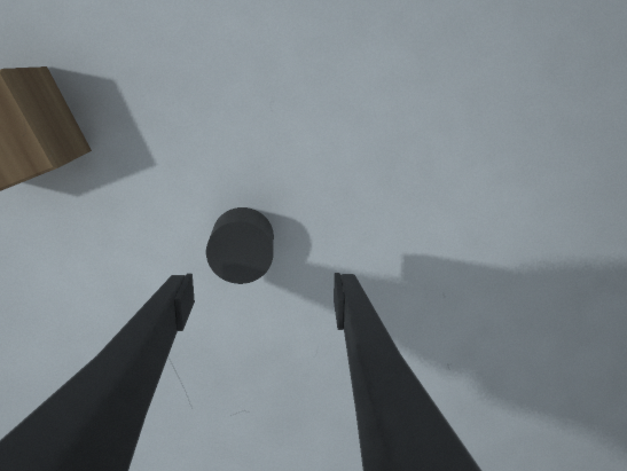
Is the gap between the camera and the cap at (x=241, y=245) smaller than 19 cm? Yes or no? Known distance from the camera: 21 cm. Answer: no
